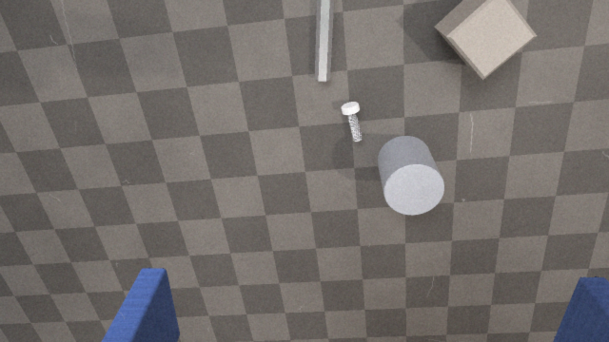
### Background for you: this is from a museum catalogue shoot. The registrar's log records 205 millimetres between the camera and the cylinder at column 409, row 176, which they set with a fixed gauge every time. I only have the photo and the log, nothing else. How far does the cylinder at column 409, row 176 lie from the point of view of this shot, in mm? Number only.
205

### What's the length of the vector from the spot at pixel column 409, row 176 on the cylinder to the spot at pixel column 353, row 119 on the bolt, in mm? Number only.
43

